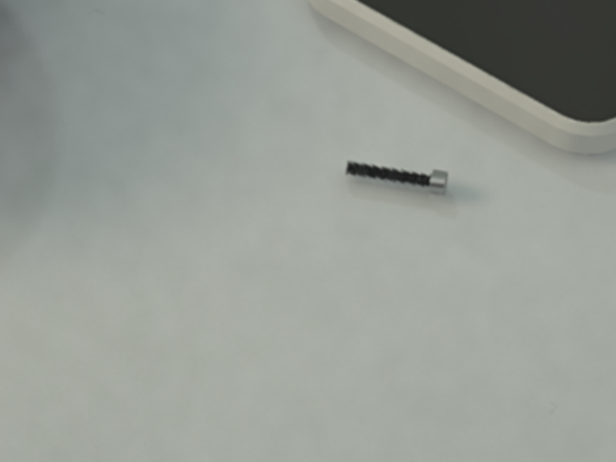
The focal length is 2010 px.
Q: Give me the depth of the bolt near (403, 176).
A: 0.379 m
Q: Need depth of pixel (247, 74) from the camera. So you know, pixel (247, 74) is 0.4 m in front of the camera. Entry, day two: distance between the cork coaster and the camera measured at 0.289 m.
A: 0.4 m
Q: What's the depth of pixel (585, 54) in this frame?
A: 0.396 m
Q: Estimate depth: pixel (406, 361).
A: 0.354 m
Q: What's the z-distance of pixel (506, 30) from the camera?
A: 0.399 m
